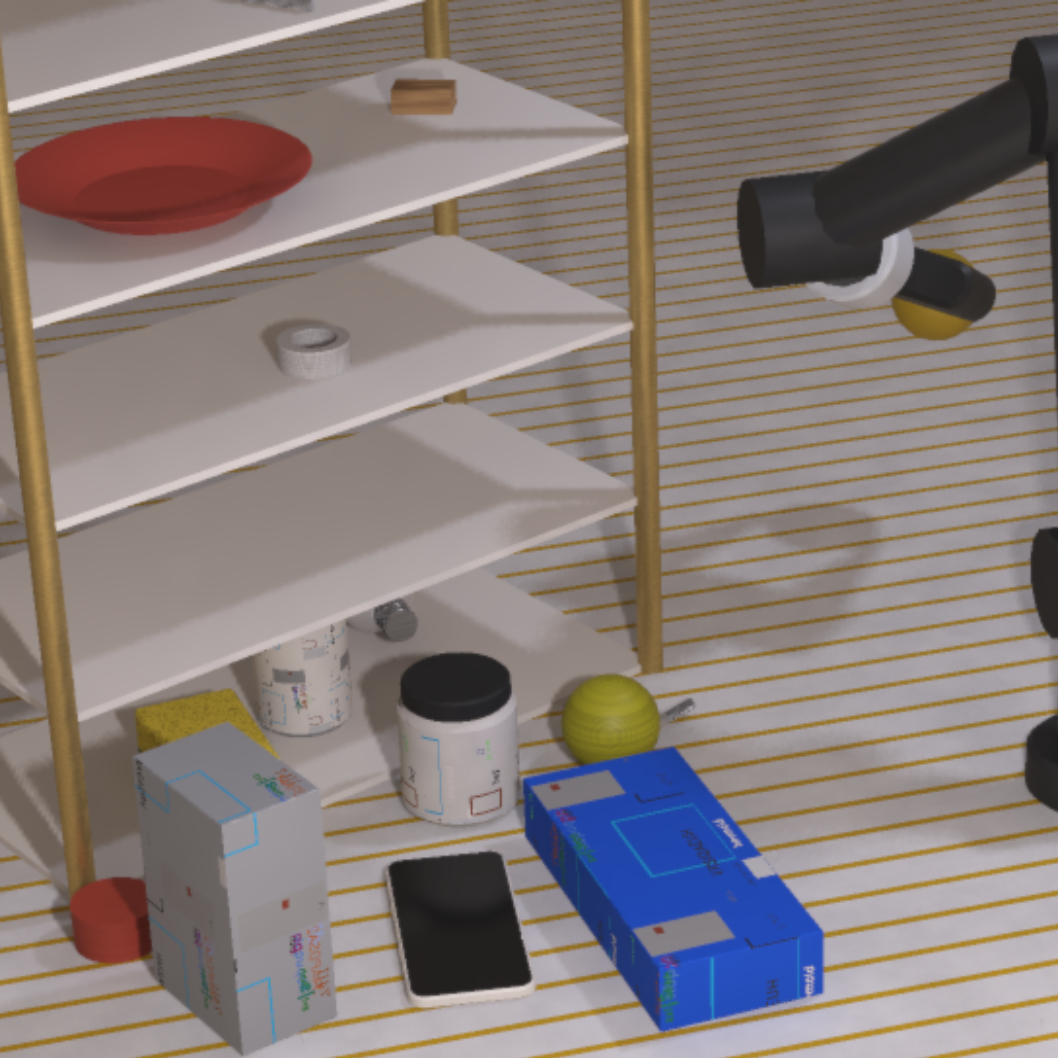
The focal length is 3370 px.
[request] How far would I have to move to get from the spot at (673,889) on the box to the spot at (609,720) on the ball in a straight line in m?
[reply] About 0.2 meters.
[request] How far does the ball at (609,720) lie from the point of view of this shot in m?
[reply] About 2.23 meters.
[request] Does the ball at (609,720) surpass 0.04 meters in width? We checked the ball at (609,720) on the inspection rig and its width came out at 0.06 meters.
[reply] Yes.
